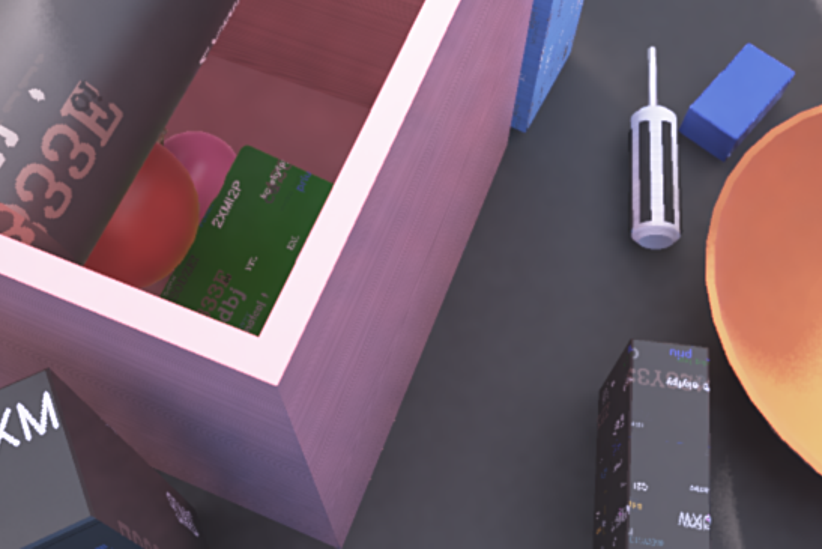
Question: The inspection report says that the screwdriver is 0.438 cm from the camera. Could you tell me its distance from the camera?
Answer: It looks closer to 0.438 metres, so I'd double-check that 0.438 cm.

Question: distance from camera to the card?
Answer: About 0.41 metres.

